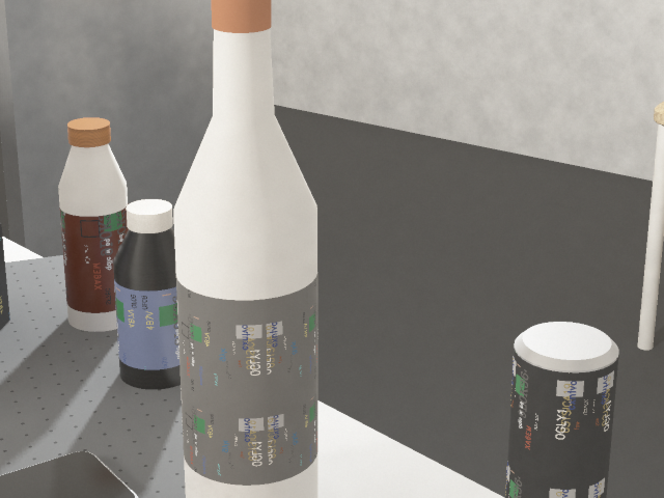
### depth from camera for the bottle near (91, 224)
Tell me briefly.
Somewhere near 39.8 inches.

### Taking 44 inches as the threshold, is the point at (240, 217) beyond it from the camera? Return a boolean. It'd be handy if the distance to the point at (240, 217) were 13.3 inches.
False

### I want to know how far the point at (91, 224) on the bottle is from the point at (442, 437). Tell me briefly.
~55.2 inches

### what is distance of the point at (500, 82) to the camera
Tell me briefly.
Looks like 144.3 inches.

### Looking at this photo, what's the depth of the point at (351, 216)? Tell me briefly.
It's 128.9 inches away.

